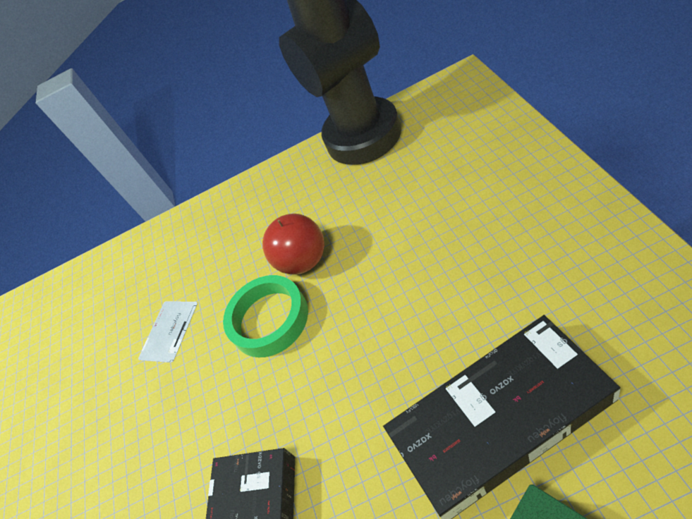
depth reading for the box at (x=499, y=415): 18.4 in
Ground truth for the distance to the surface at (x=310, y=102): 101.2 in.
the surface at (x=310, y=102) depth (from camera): 101.2 in
